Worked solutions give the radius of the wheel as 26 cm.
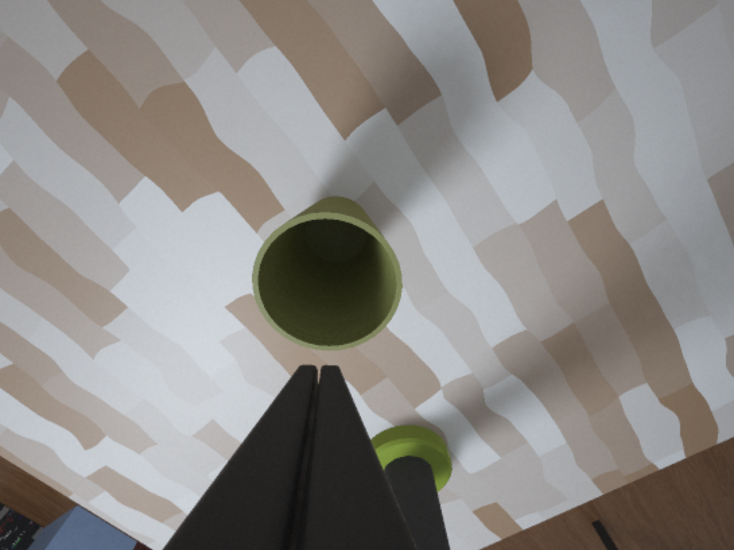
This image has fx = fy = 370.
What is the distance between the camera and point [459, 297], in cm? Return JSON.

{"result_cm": 31.2}

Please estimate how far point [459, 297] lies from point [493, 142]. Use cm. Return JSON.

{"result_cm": 12.1}

